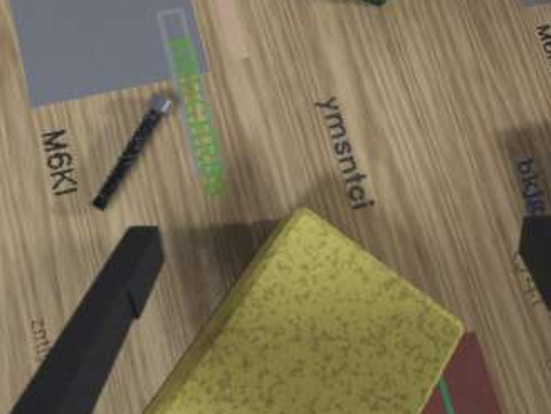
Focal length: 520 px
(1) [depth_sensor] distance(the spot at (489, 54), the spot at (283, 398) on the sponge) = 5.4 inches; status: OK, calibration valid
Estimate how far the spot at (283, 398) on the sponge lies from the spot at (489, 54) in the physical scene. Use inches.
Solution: Measured in 3D, the distance from the spot at (283, 398) on the sponge to the spot at (489, 54) is 5.4 inches.
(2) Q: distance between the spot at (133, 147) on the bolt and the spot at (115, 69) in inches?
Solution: The distance from the spot at (133, 147) on the bolt to the spot at (115, 69) is 1.1 inches.
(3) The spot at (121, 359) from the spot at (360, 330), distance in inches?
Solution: Going straight from the spot at (121, 359) to the spot at (360, 330) covers 2.7 inches.
